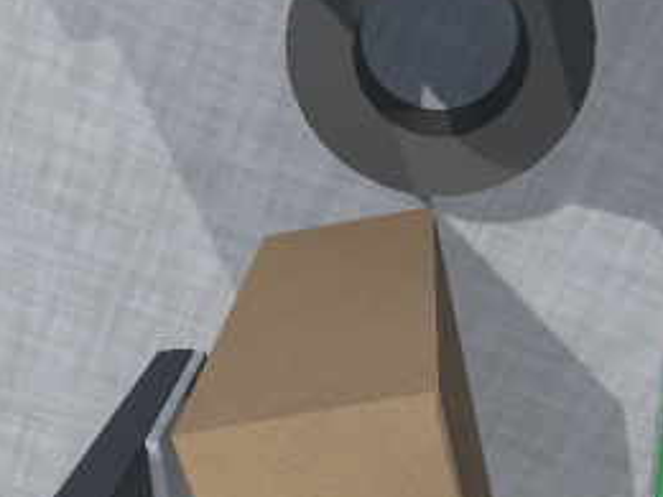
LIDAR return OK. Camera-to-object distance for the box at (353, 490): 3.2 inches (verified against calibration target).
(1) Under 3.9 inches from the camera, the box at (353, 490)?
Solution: yes
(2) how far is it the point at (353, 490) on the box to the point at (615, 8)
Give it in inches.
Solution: about 2.9 inches
